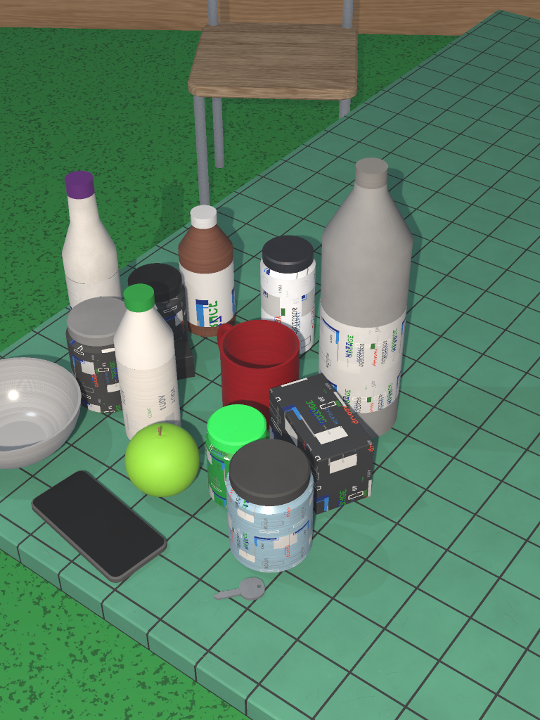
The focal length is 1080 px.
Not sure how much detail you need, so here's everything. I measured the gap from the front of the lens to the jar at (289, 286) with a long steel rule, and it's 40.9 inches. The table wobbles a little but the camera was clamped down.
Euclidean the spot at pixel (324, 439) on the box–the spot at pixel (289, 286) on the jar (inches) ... 7.4
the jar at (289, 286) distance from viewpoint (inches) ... 40.9
